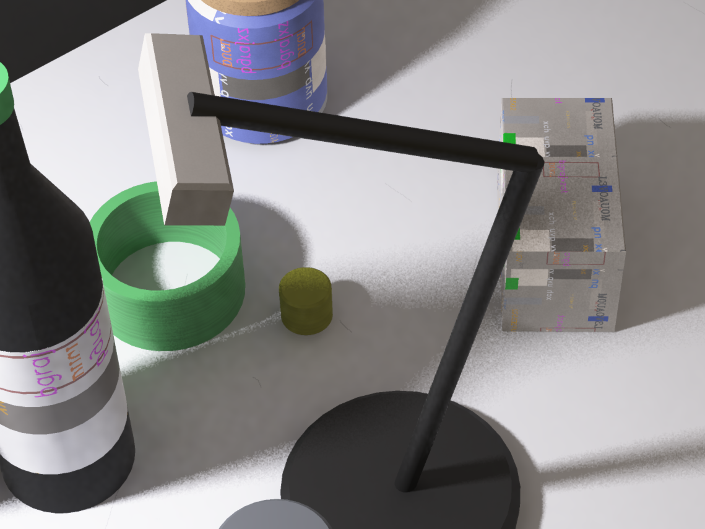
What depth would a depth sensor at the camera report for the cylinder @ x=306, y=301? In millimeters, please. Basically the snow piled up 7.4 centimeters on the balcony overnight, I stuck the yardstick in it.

1096 mm.

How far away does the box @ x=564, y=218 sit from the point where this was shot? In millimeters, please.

1070 mm.

